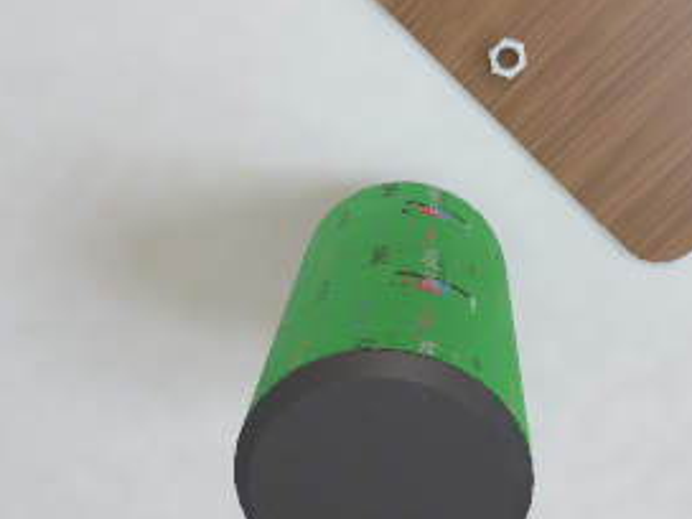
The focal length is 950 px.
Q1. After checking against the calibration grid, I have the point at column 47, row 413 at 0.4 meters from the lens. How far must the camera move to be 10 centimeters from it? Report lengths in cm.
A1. 30

